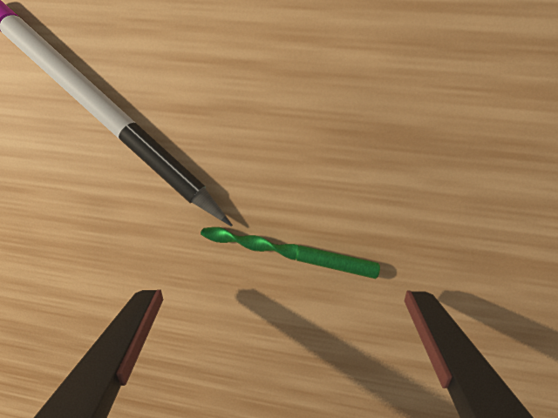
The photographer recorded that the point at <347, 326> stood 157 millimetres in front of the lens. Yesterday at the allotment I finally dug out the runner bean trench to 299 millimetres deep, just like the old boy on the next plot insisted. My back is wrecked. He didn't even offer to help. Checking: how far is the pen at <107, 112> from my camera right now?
145 millimetres
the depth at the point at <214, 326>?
167 millimetres
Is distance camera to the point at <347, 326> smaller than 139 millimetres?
nope
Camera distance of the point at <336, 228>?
150 millimetres
